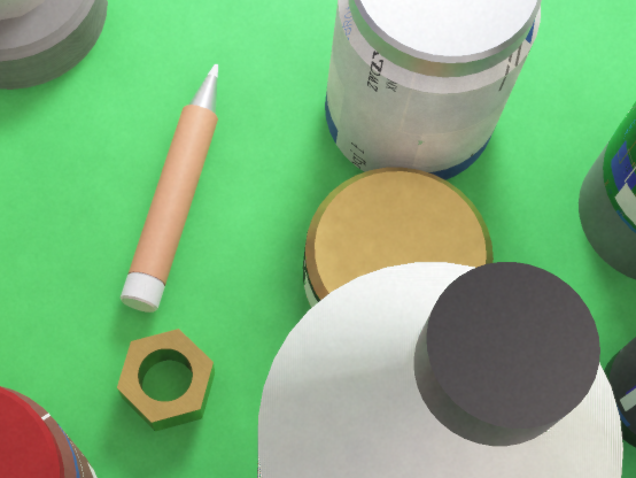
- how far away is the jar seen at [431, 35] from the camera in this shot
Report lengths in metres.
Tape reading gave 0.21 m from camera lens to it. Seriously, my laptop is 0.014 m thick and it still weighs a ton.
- The camera is 0.21 m from the jar seen at [431, 35].
